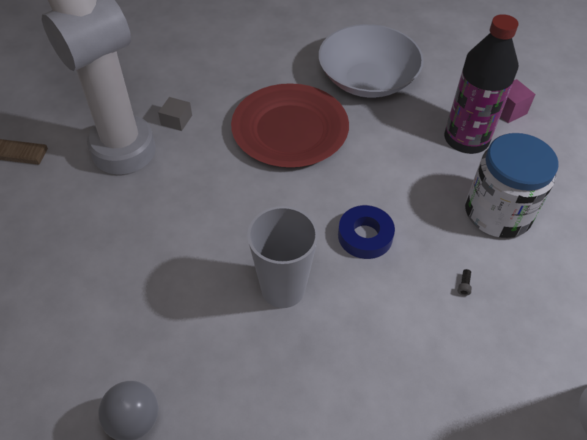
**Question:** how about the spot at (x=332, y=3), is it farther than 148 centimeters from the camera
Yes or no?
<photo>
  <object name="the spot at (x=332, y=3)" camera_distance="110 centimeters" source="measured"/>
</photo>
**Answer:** no

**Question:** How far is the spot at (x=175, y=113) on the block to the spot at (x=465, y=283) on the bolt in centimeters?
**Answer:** 47 centimeters

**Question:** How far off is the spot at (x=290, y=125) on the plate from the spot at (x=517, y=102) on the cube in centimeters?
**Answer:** 33 centimeters

